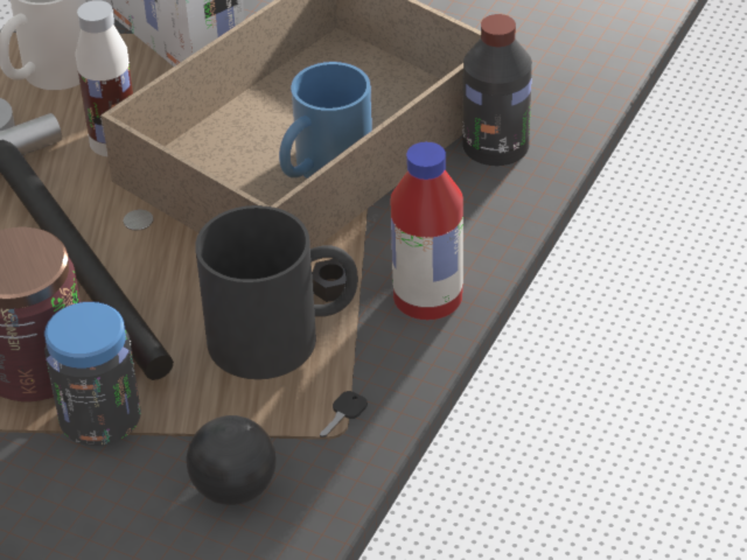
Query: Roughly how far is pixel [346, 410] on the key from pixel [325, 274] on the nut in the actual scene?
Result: 0.15 meters
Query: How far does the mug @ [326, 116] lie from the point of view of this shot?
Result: 1.68 meters
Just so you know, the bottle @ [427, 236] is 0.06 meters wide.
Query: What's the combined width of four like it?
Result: 0.24 meters
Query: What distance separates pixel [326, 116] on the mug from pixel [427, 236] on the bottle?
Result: 0.2 meters
